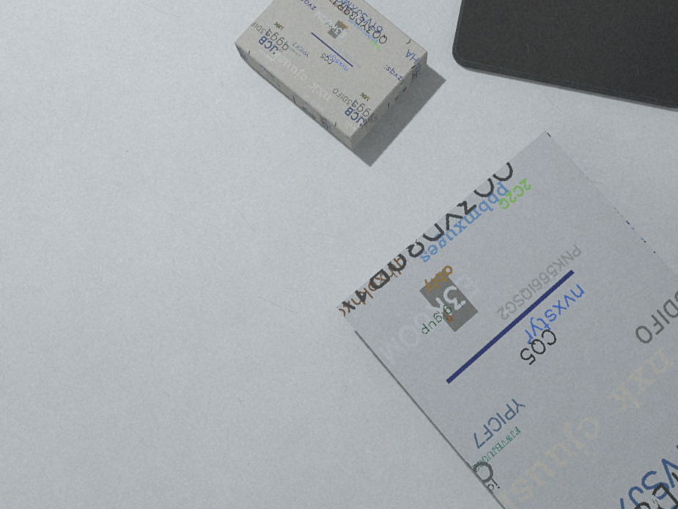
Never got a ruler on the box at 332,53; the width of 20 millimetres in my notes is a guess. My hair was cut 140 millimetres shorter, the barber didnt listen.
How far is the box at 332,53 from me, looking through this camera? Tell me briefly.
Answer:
Maybe 542 millimetres.
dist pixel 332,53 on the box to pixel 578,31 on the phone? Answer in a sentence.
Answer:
That's roughly 150 millimetres.
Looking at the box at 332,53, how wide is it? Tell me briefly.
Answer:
91 millimetres
